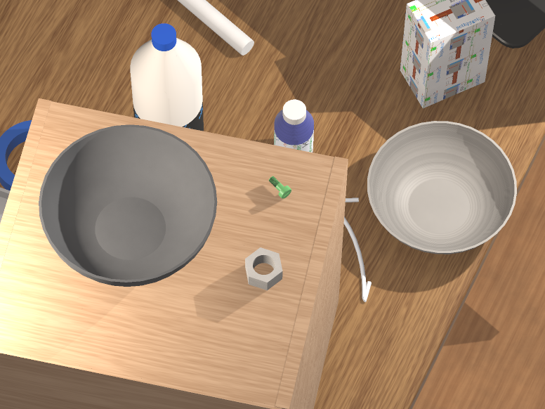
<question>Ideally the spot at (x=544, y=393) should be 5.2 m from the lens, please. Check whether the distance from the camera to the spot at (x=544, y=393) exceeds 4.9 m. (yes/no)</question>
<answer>No.</answer>
